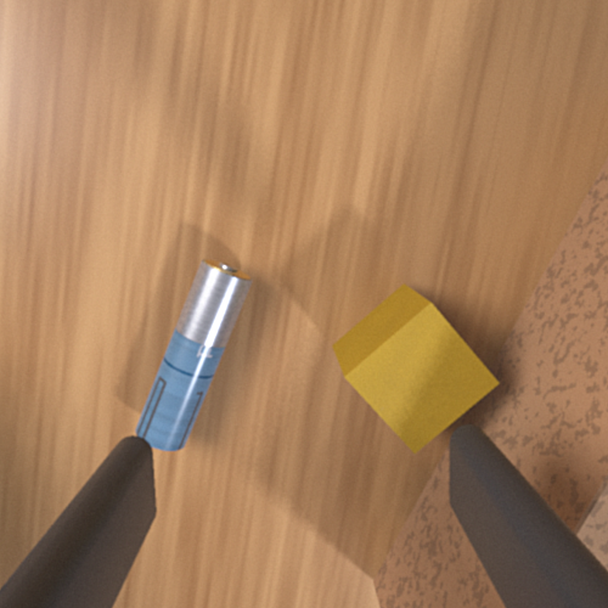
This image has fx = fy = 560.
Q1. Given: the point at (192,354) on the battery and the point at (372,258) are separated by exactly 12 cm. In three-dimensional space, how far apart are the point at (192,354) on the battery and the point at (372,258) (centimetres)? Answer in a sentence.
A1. In the real scene, the point at (192,354) on the battery and the point at (372,258) are separated by 12 cm, point to point.

